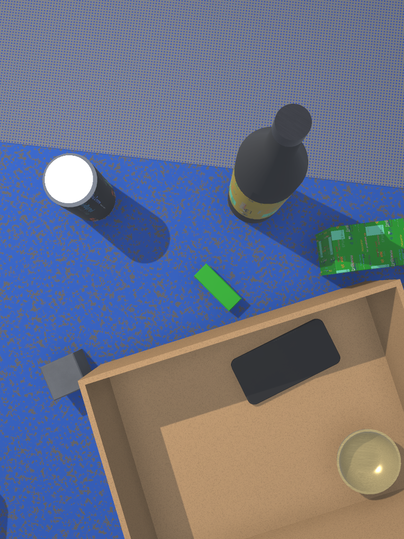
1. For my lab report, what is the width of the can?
Approximately 6.2 centimeters.
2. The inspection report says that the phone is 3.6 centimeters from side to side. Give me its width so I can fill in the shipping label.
3.6 centimeters, going by the figure you gave.
